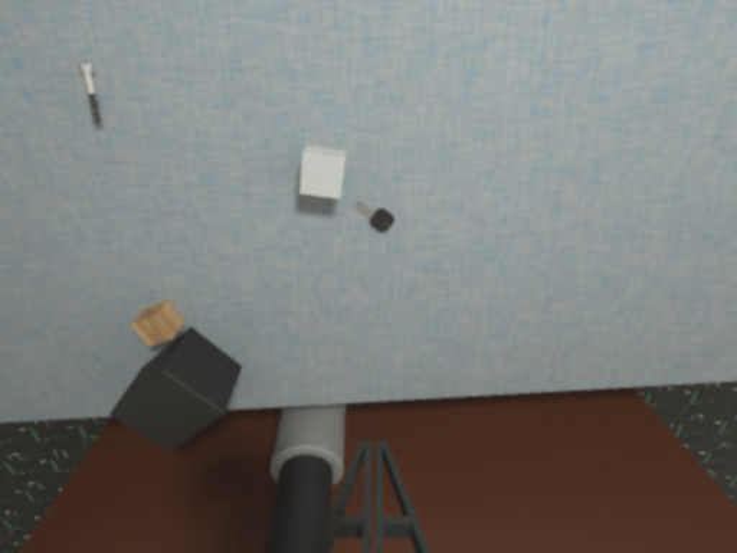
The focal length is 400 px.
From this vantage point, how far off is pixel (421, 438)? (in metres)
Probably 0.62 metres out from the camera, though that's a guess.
I'd say 0.623 metres.
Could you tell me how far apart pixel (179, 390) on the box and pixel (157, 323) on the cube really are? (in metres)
roughly 0.066 metres
